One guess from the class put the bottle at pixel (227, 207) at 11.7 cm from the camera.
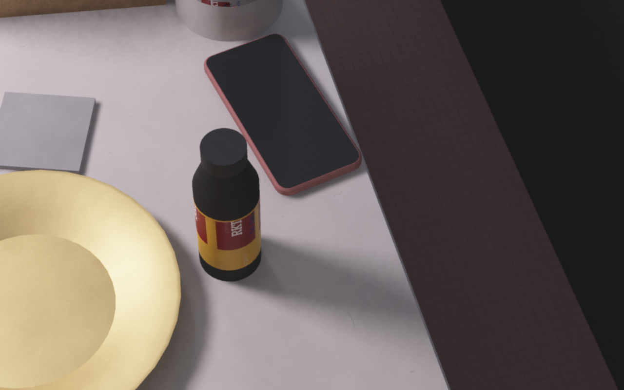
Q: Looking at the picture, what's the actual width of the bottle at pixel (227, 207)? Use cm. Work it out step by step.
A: Depth ≈ 85.3 cm
Endpoints: (194, 206), (259, 203)
Size in pixels = √((259 − 194)² + (206 − 203)²) = 65 px
Focal length ≈ 1300 px
Real size = depth × size in pixels / focal length = 85.3 × 65 / 1300 = 4.3 cm
